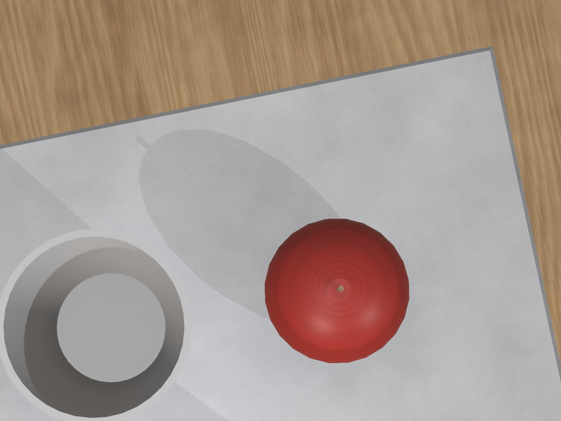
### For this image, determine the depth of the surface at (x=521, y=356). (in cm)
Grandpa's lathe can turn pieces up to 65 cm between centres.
79.6 cm

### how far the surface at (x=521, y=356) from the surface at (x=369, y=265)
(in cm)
9.8 cm

